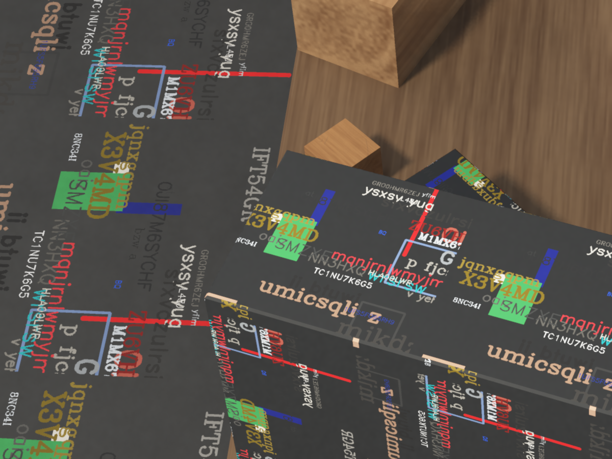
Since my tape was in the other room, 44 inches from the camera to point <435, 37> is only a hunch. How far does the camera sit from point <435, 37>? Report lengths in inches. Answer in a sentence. The camera is separated from point <435, 37> by 42 inches.
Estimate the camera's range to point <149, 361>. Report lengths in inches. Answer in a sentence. The range from the camera to point <149, 361> is 78 inches.
